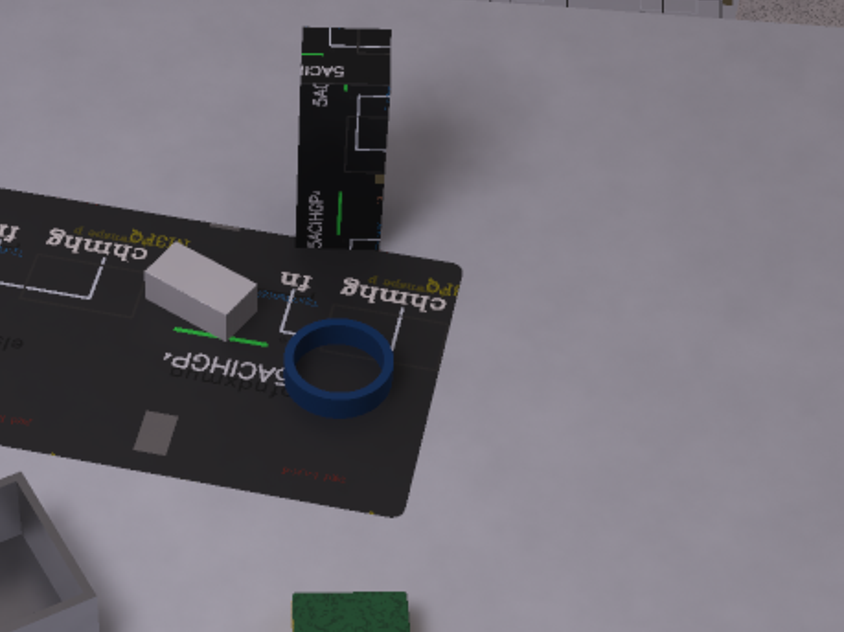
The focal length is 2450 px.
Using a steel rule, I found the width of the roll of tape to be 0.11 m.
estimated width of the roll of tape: 0.11 m
